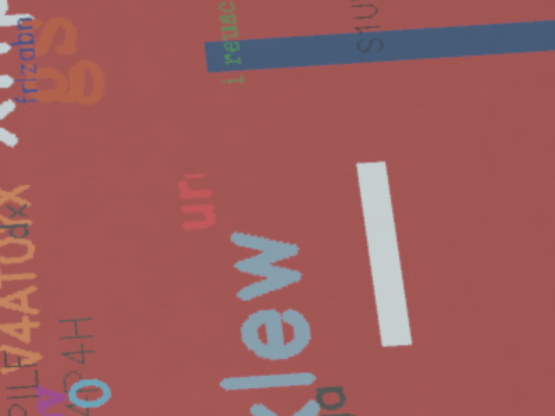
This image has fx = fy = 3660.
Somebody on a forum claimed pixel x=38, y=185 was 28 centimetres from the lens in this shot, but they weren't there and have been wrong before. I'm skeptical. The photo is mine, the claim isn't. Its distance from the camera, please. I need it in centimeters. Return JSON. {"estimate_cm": 32.7}
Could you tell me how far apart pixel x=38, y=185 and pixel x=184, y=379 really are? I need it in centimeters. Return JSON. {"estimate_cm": 2.4}
